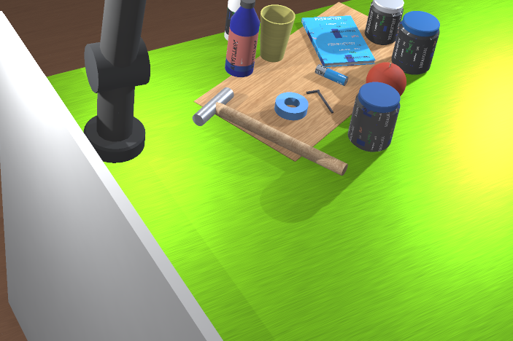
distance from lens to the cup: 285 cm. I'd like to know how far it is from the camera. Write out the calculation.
Depth = 285.0 cm (from the question)
No estimate is needed, so the answer is 285.0 cm.
